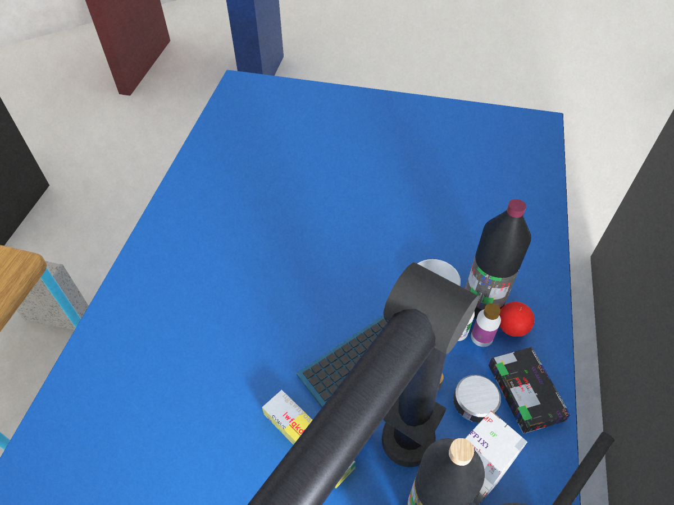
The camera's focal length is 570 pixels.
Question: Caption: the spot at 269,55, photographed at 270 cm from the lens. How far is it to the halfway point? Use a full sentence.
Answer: That would be 135 cm.

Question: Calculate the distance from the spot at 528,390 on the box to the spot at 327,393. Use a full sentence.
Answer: Measured in 3D, the distance from the spot at 528,390 on the box to the spot at 327,393 is 38.6 cm.

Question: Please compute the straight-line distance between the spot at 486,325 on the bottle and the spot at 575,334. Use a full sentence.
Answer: The spot at 486,325 on the bottle and the spot at 575,334 are 94.8 cm apart.

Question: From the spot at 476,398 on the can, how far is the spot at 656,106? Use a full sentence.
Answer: From the spot at 476,398 on the can to the spot at 656,106 it is 224.7 cm.

